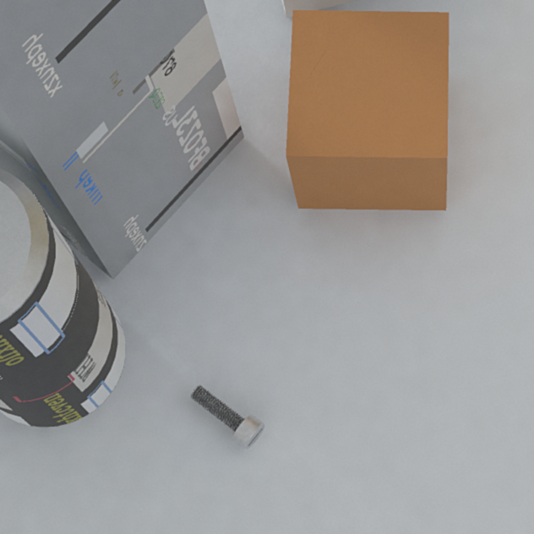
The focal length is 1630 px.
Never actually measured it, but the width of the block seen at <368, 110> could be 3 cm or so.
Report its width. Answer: That'd be about 5.5 cm.
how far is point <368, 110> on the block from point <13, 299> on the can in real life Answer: Just about 15.2 cm.
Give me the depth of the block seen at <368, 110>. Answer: The camera is 56.2 cm from the block seen at <368, 110>.
